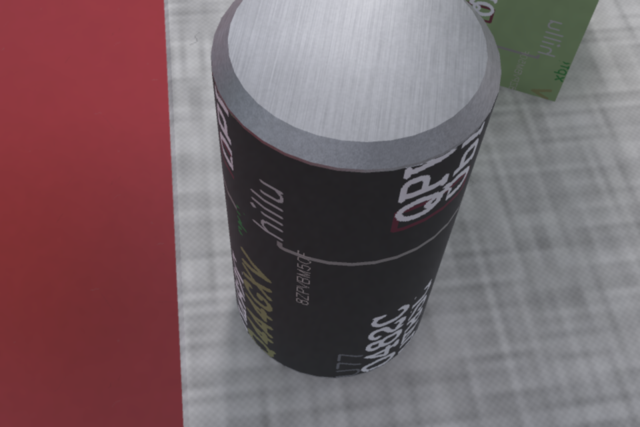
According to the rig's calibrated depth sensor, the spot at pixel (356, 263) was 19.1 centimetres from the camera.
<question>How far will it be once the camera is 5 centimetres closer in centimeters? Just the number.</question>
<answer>14.1</answer>
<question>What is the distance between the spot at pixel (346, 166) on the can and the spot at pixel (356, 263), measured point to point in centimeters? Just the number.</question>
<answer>3.9</answer>
